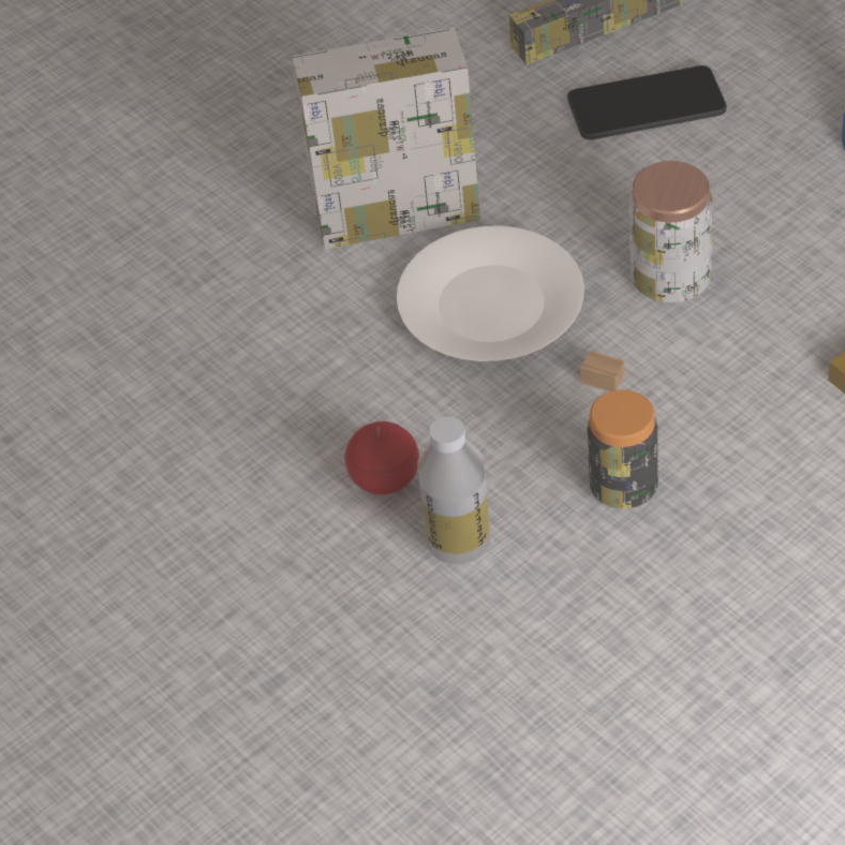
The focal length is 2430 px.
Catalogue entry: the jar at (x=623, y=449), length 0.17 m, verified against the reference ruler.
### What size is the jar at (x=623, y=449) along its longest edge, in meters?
0.17

